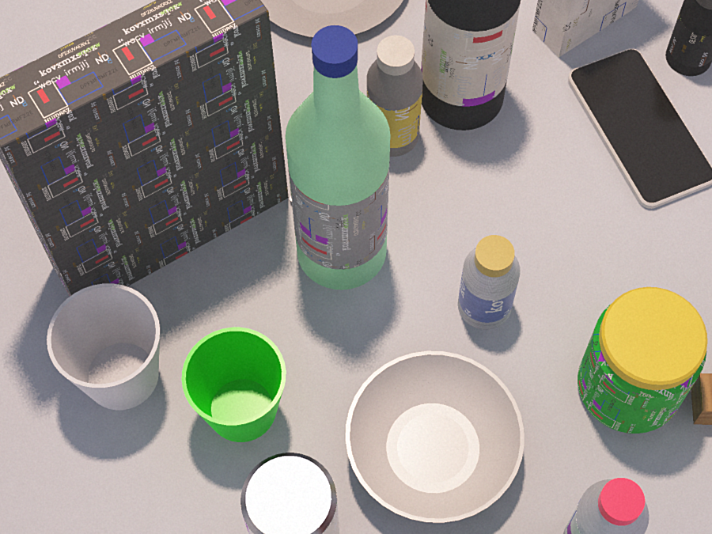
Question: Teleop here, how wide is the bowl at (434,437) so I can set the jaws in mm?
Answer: 135 millimeters.

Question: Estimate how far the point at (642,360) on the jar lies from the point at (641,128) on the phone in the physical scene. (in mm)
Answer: 279 millimeters.

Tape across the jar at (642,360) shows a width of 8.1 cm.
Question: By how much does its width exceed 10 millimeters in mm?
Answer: 71 millimeters.

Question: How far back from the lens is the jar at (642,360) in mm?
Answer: 970 millimeters.

